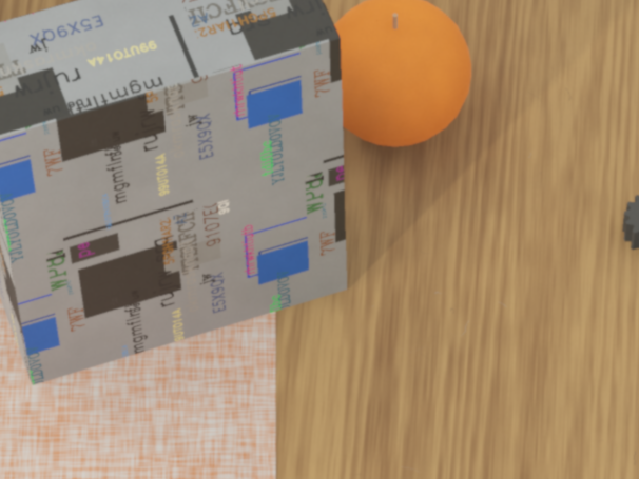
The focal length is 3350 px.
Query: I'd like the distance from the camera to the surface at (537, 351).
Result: 1.7 meters.
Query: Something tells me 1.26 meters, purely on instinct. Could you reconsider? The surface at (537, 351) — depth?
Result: 1.7 meters.
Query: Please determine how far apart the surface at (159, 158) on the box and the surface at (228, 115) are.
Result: 0.04 meters.
